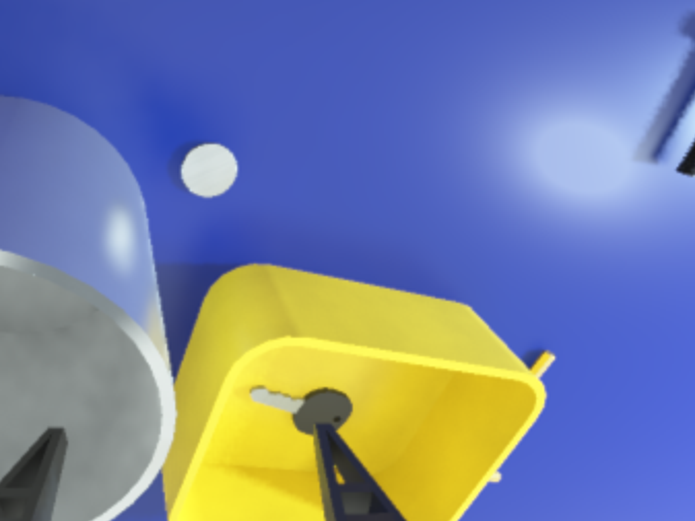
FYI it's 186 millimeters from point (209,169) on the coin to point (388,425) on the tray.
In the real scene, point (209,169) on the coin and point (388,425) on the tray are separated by 186 millimeters, point to point.
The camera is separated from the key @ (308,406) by 300 millimeters.
